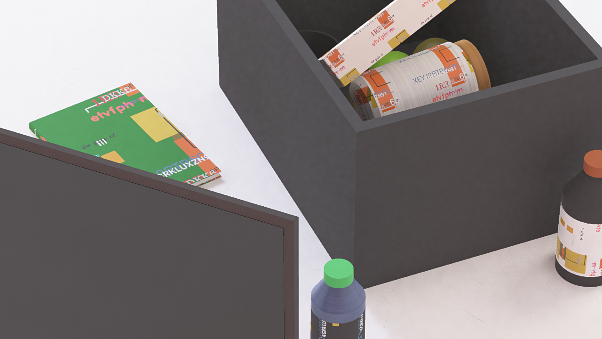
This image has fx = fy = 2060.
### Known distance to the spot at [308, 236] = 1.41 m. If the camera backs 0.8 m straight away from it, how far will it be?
2.21 m.

